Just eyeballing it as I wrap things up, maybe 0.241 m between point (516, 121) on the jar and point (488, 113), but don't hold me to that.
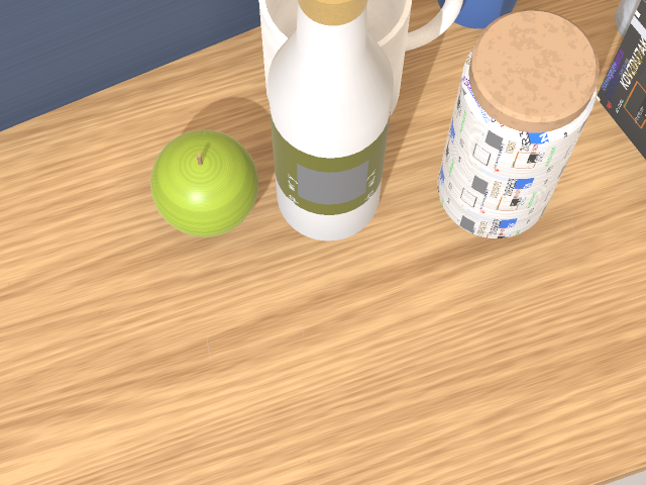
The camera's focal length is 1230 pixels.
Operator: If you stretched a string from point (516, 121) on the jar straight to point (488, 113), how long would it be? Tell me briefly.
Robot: Estimated: 0.016 m.
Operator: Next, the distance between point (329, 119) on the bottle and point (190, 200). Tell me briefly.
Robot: Close to 0.124 m.
